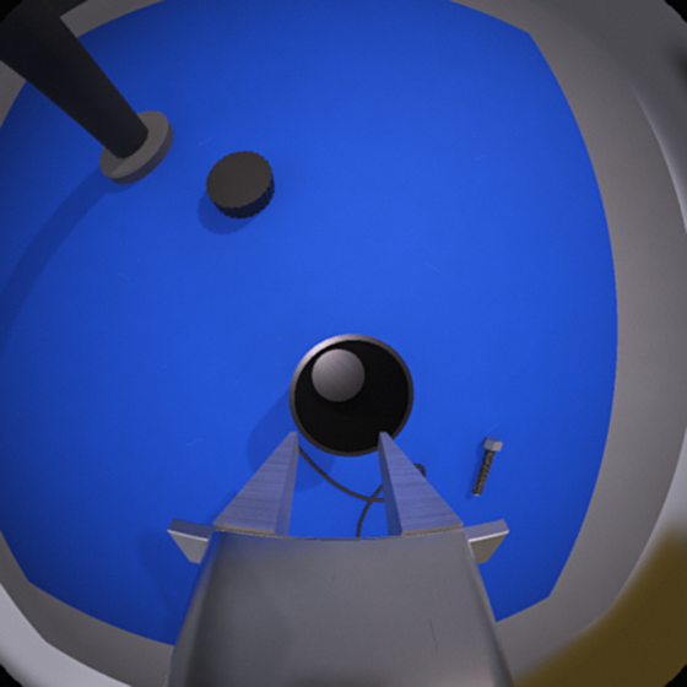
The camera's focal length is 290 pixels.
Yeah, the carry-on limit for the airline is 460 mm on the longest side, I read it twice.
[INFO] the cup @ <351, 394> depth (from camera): 248 mm
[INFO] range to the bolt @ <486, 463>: 259 mm
